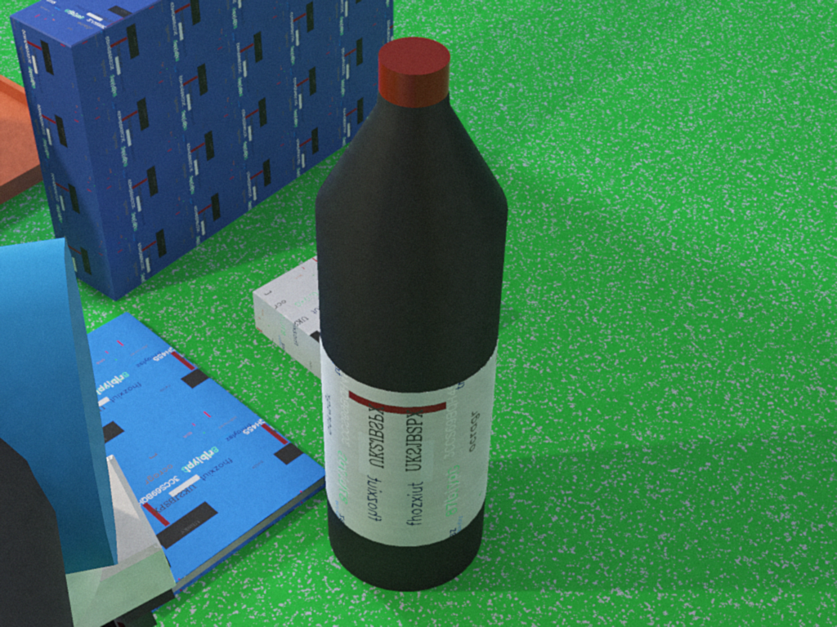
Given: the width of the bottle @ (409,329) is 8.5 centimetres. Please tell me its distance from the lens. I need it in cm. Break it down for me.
Physical size: about 8.5 cm (from the question)
Endpoints: (319, 314), (499, 314)
Apparent size = 499 - 319 = 180 px
Focal length: about 1360 px
Distance = focal length * physical size / apparent size = 1360 * 8.5 / 180 = 64.2 cm
